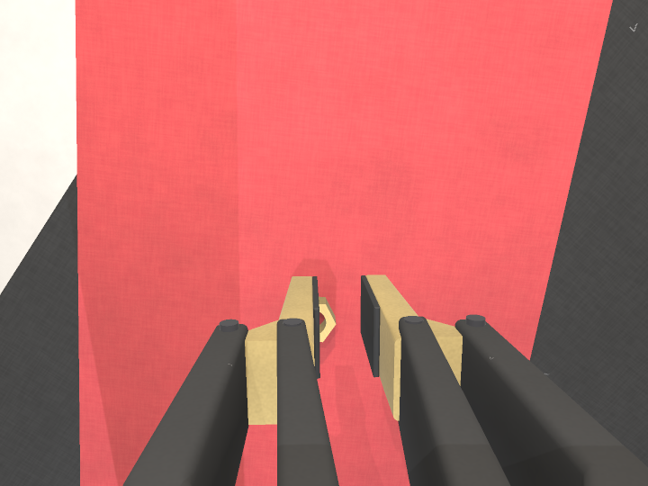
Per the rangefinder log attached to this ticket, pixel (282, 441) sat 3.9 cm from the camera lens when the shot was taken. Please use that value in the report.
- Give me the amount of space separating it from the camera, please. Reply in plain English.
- The stated value is 3.9 cm.
